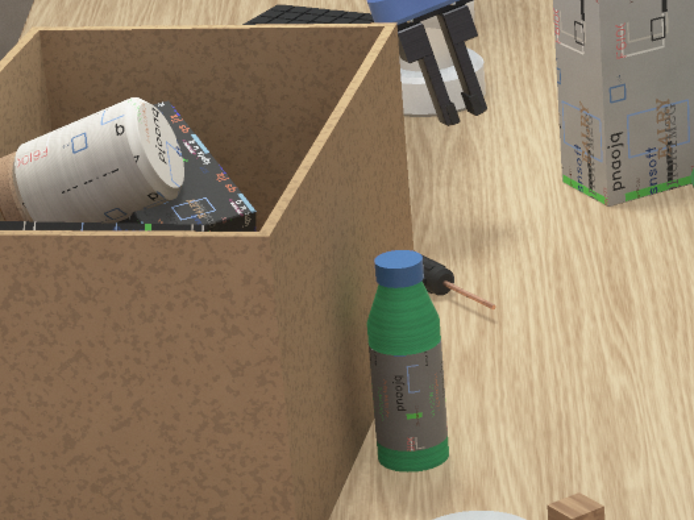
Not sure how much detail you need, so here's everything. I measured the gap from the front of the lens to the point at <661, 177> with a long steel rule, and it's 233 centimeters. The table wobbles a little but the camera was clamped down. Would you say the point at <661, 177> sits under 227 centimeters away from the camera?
no

